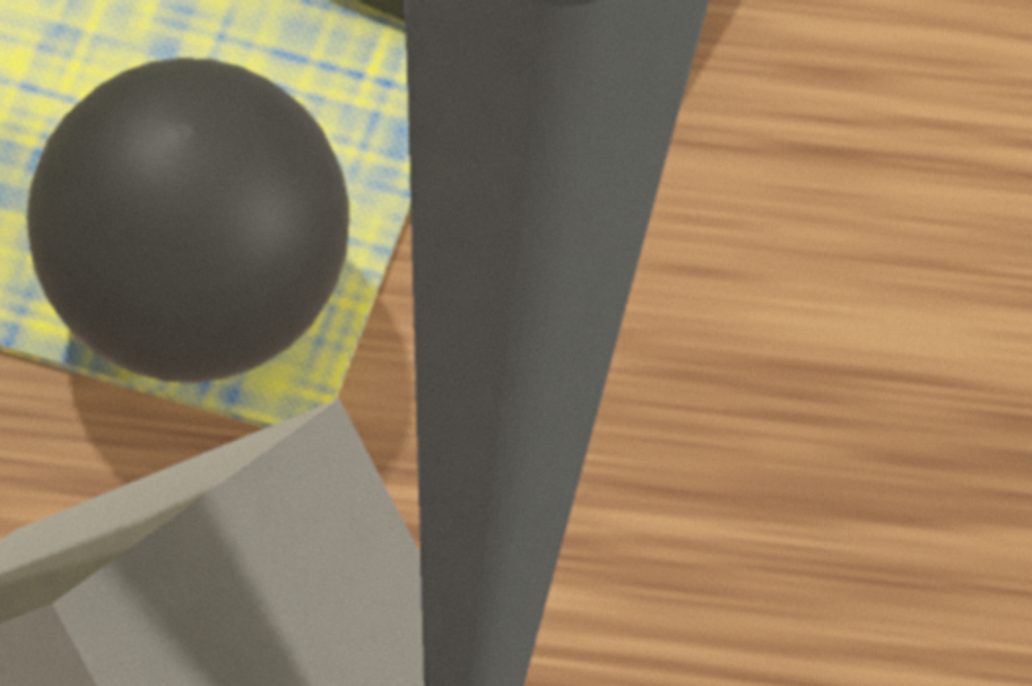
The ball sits 29.2 in from the camera.
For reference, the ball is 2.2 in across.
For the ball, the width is 2.2 in.
